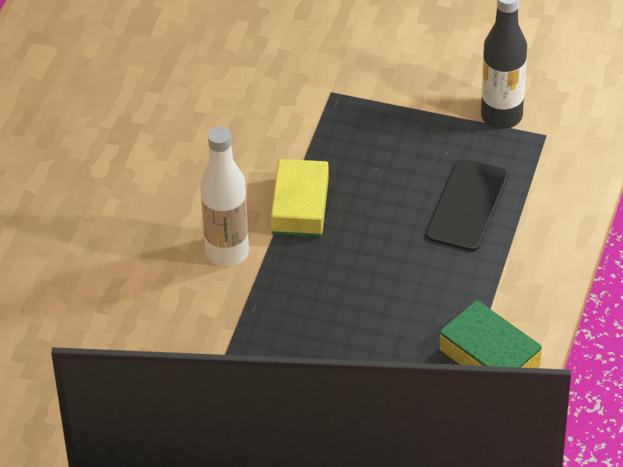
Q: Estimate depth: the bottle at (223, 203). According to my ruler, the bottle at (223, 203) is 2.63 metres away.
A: 2.63 metres
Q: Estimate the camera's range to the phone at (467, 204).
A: 2.75 metres
